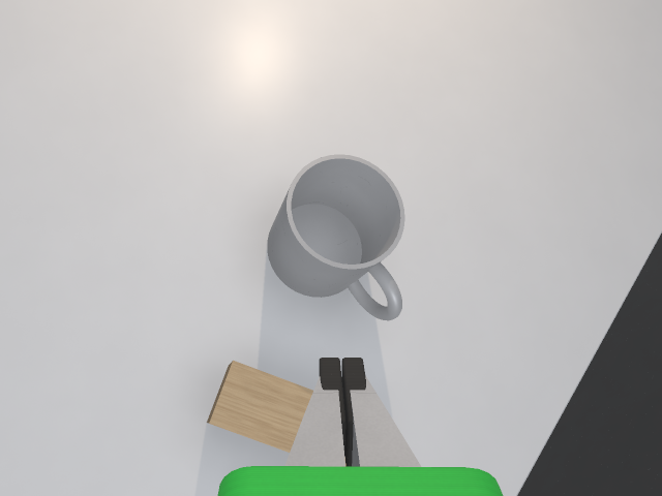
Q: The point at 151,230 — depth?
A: around 0.386 metres
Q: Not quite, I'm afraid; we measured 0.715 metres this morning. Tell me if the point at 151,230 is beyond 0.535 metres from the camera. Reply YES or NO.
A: YES
